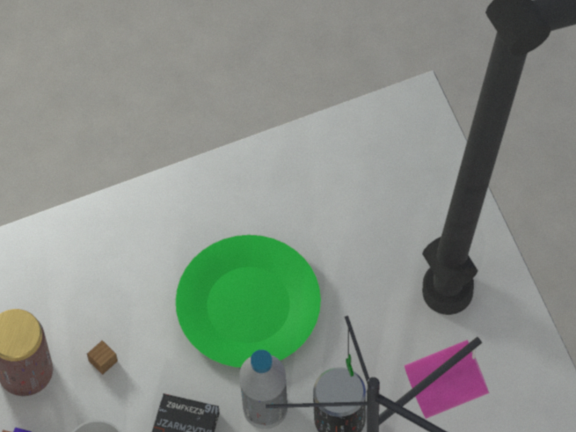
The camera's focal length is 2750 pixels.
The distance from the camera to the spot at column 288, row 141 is 14 feet.
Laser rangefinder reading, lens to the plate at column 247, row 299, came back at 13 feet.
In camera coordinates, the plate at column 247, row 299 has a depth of 13 feet.
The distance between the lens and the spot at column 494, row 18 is 11 feet.
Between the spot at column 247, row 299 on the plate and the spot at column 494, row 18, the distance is 3 feet.
